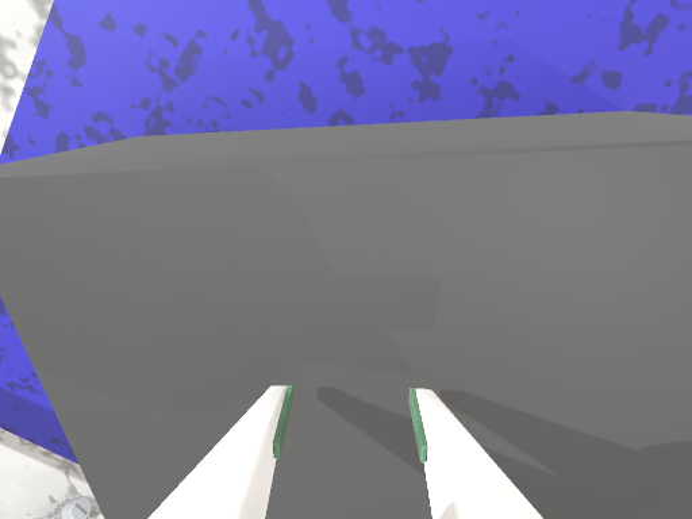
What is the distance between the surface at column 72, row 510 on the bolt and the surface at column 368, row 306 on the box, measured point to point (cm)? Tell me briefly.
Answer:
About 28.4 cm, straight-line.
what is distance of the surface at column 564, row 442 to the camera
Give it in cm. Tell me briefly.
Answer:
Depth: 11.2 cm.
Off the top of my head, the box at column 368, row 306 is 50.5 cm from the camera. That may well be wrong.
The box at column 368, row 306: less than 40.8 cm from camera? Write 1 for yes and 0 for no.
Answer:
1
